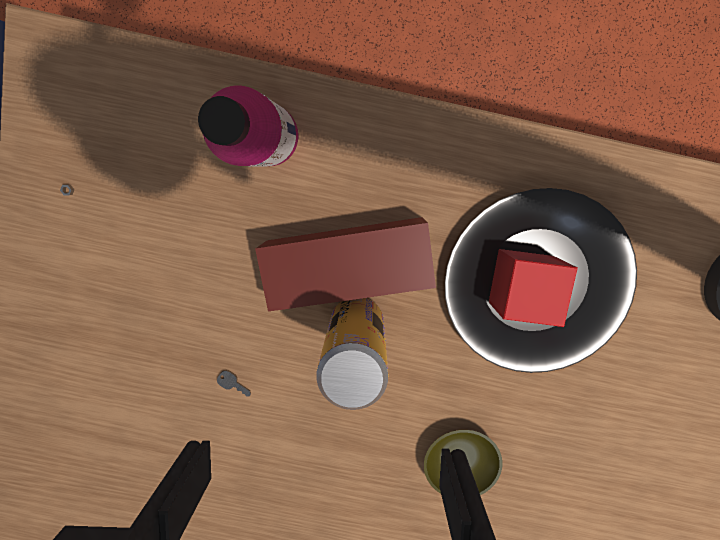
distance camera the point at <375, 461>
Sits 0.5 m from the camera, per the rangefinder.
0.5 m

